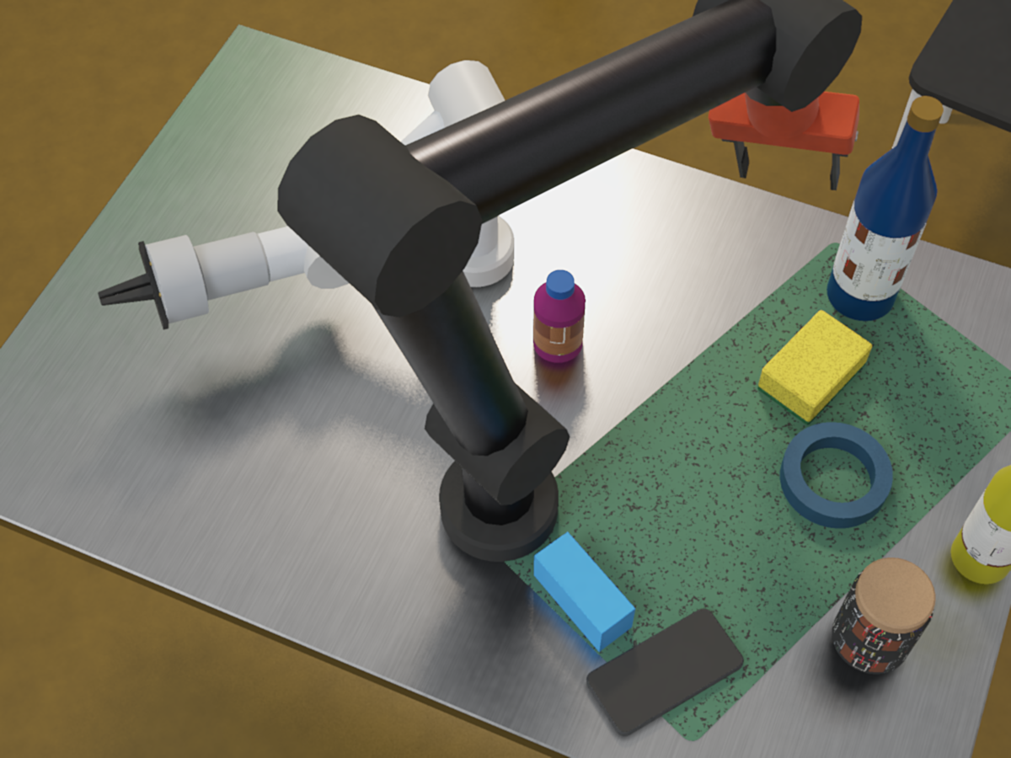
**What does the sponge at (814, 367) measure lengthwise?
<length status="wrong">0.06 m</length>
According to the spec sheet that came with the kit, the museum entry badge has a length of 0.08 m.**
0.11 m

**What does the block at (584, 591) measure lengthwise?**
0.11 m

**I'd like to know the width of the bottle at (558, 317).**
0.05 m

